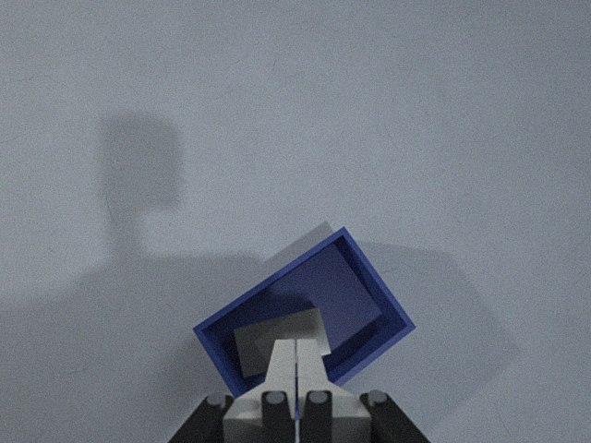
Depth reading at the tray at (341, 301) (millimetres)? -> It's about 255 mm away.
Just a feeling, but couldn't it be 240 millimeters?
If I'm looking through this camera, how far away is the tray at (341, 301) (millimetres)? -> Somewhere near 255 mm.
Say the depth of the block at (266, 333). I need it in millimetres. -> 228 mm from the camera.
